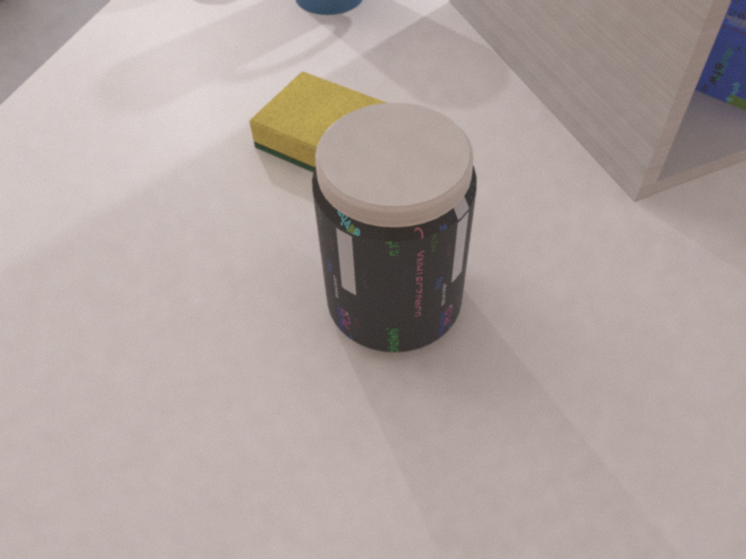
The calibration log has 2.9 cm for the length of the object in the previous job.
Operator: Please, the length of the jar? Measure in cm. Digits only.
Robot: 14.8
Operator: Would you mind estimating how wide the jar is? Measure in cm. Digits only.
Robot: 8.4
